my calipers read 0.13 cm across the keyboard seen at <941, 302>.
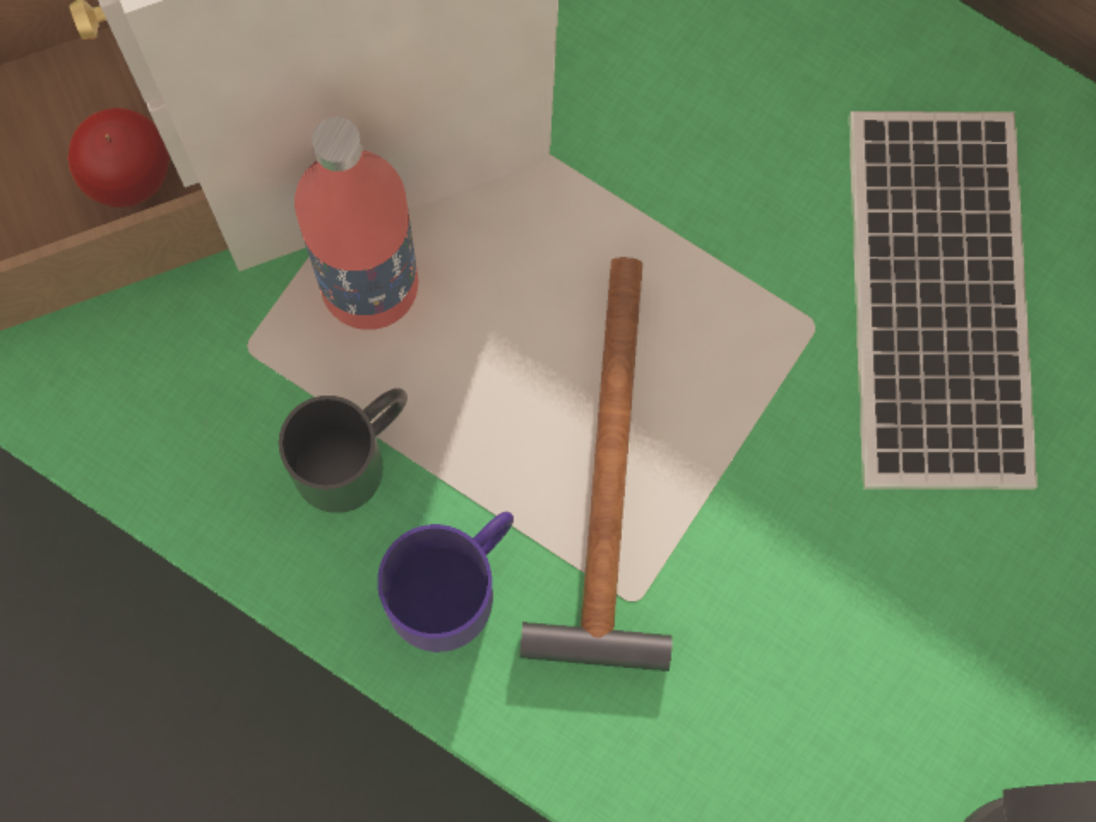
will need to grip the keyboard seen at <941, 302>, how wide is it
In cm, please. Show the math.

0.13 cm can't be right, so I'll go by the picture.
Depth ≈ 150.3 cm
Opposite edges: (857, 303), (1025, 297)
Apparent size = √((1025 − 857)² + (303 − 297)²) = 168 px
Focal length ≈ 1960 px
True size = depth × apparent size / focal length = 150.3 × 168 / 1960 = 12.9 cm
